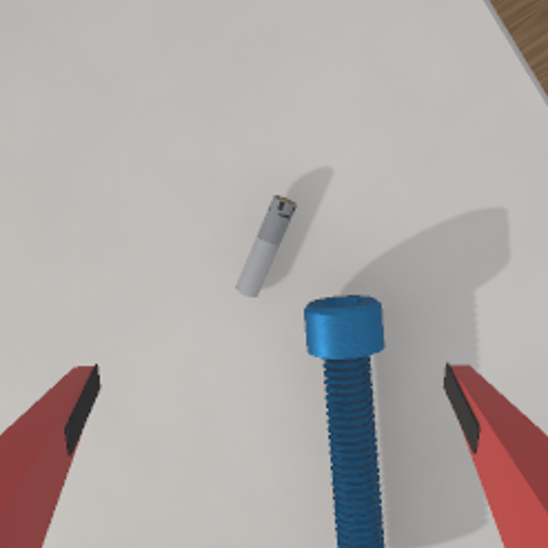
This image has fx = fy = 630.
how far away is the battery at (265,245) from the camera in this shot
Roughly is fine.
10 in

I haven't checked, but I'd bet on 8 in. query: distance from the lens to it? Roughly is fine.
10 in

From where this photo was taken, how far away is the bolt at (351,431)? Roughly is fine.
10 in

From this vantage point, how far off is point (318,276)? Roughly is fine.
11 in

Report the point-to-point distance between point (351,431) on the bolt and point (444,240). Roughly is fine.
3 in

